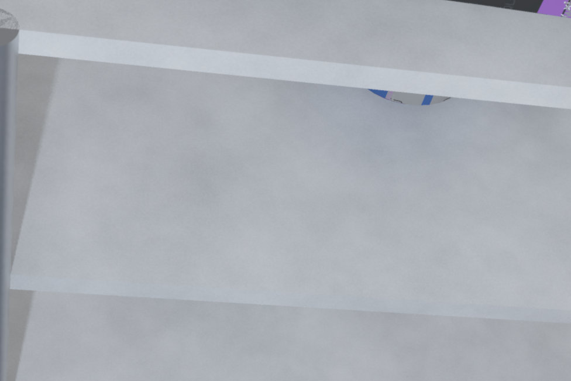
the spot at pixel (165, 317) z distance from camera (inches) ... 26.7
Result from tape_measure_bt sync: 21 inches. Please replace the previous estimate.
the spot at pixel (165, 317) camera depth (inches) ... 21
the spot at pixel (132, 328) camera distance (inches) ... 20.7
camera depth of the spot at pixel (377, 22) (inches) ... 13.3
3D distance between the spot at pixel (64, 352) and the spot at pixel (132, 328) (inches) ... 1.3
